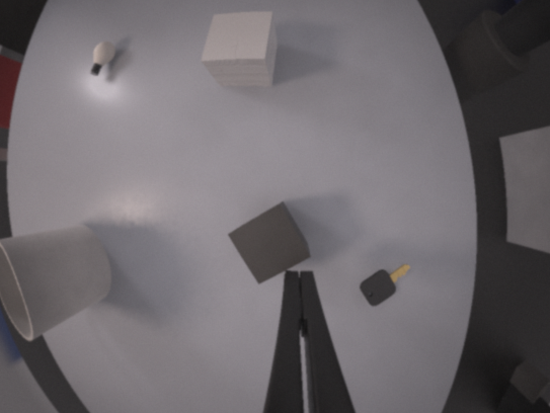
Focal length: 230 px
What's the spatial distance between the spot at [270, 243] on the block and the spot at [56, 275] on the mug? 184 mm.
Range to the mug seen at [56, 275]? 127 mm.
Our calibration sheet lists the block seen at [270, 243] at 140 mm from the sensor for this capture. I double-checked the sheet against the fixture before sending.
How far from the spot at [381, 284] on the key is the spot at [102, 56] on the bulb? 351 mm.
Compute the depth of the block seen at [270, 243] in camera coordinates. 140 mm.
